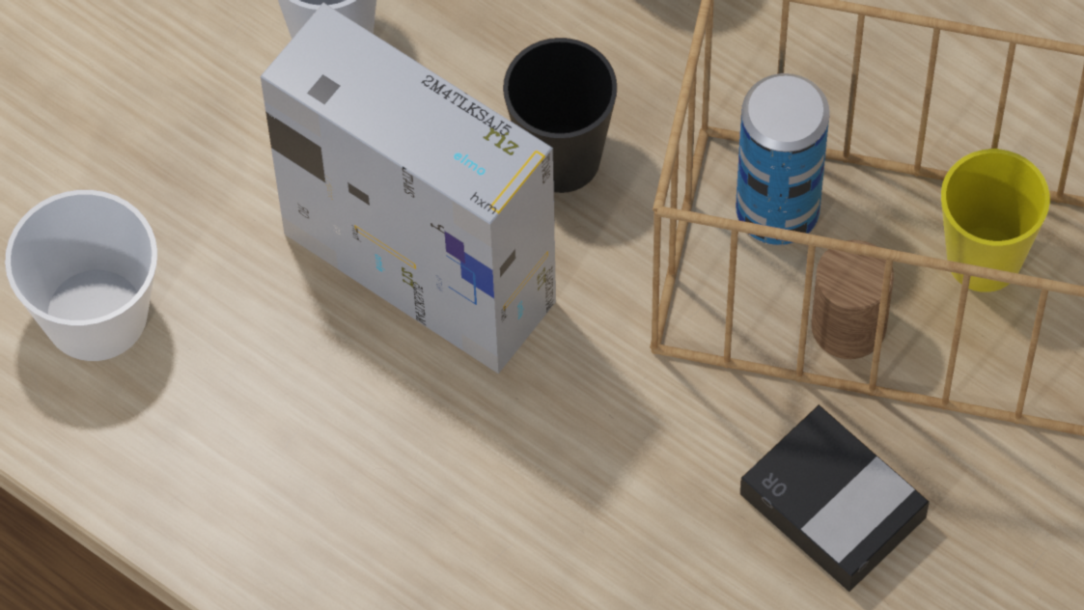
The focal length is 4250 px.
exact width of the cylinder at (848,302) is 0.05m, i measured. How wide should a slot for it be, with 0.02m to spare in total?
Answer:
0.07m
